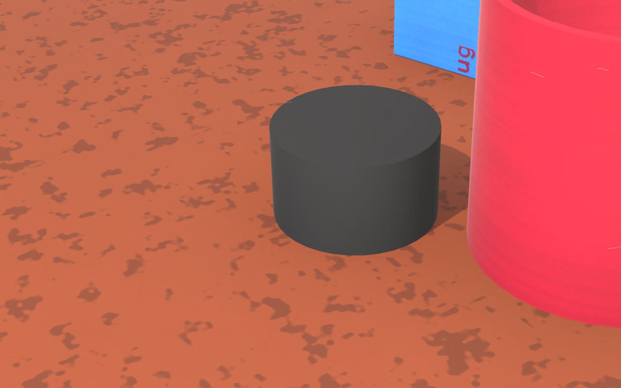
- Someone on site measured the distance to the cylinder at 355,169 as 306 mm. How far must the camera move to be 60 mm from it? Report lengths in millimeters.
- 246 mm
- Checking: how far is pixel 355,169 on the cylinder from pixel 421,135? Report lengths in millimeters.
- about 26 mm
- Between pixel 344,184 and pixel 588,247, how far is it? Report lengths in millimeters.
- about 69 mm
